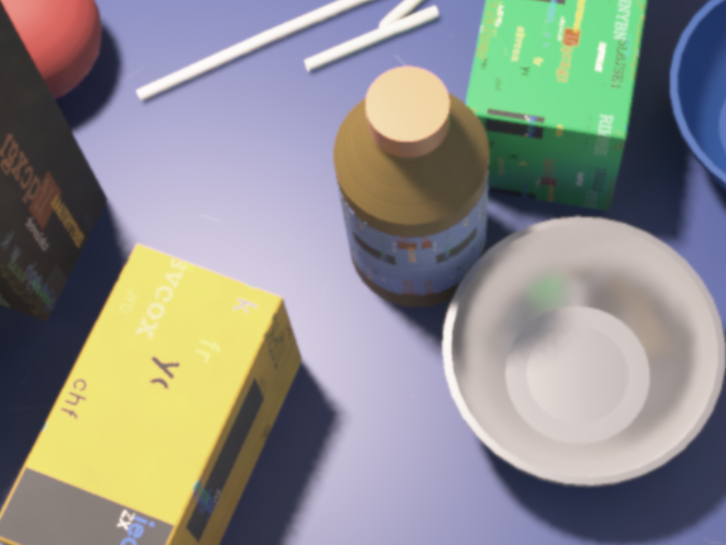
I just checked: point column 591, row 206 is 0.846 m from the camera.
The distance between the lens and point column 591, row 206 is 0.846 m.
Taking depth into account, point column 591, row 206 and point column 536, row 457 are 0.158 m apart.
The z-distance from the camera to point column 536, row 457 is 0.777 m.
